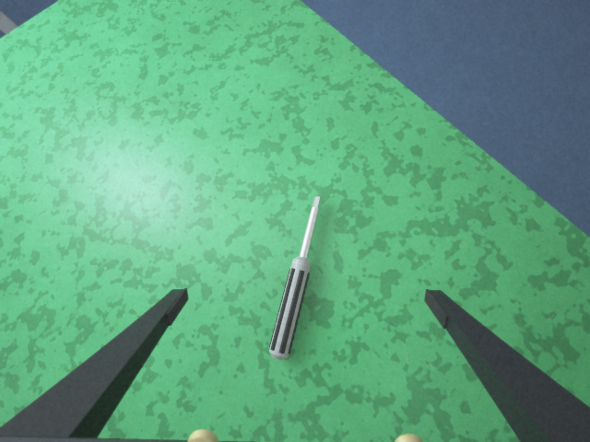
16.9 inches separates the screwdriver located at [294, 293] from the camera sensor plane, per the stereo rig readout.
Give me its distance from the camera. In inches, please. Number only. 16.9
